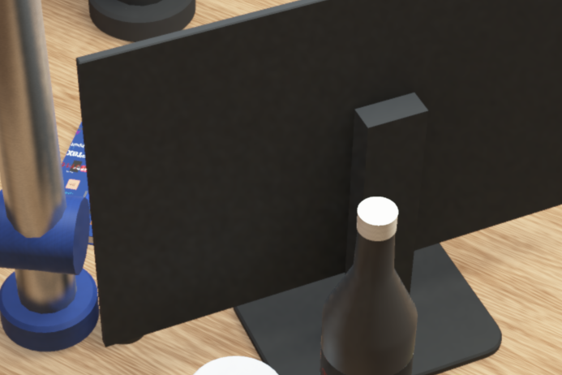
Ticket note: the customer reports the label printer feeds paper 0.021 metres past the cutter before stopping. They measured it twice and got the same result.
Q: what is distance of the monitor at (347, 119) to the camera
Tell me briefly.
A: Close to 1.34 metres.
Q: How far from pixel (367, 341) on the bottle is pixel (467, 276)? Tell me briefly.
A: Estimated: 0.34 metres.
